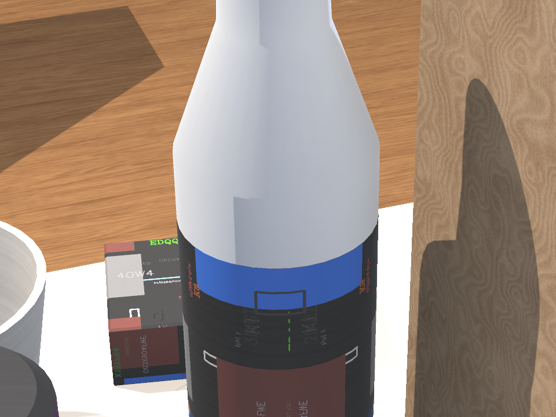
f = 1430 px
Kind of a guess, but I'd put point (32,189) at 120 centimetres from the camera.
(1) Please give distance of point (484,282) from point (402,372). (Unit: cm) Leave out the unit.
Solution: 13.3
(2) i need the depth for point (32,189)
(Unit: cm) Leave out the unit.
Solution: 186.5
